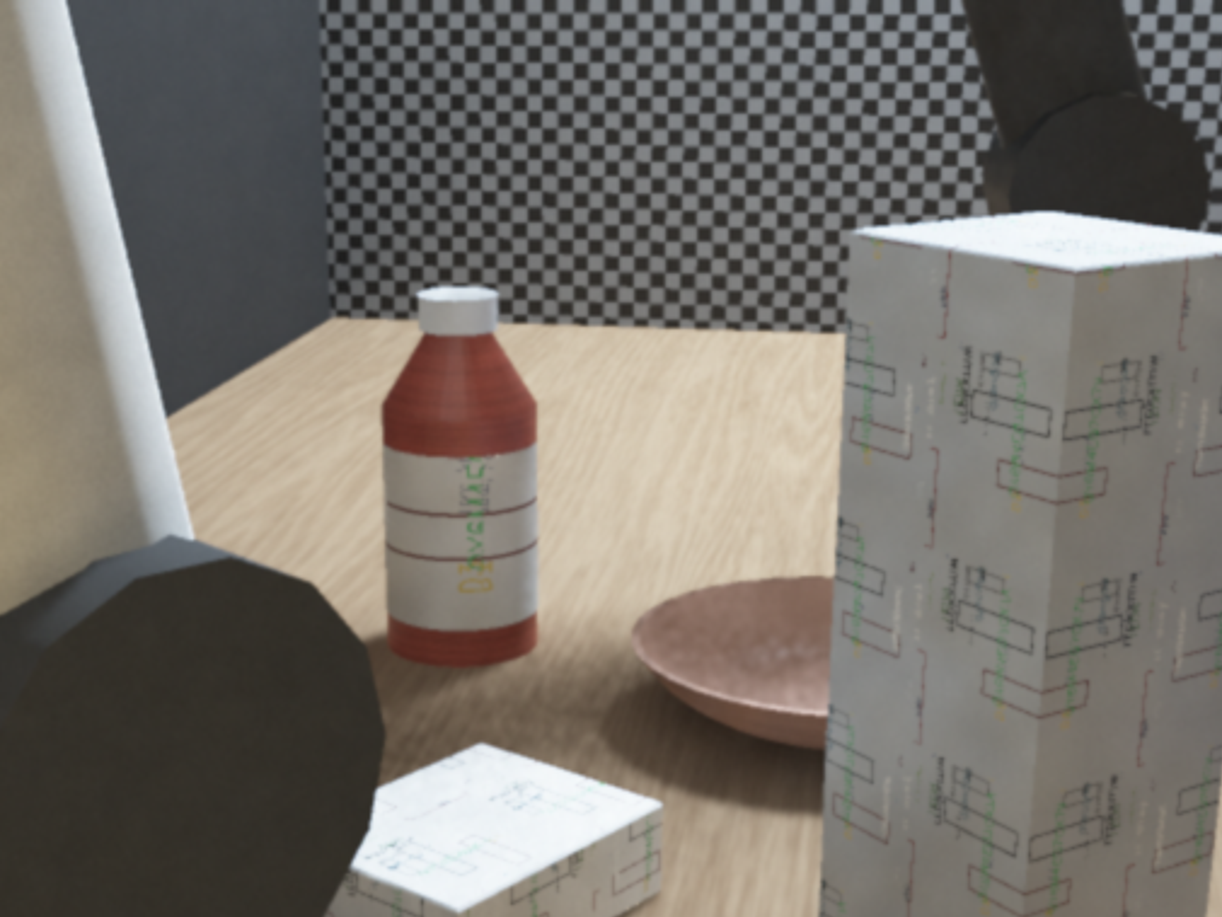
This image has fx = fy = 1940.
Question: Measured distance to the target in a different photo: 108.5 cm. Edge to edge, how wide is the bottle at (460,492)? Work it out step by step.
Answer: Depth ≈ 73.6 cm
Endpoints: (383, 477), (535, 477)
Span in the image = 535 − 383 = 152 px
Actual span = depth × span in the image / focal length = 73.6 × 152 / 1940 = 5.8 cm
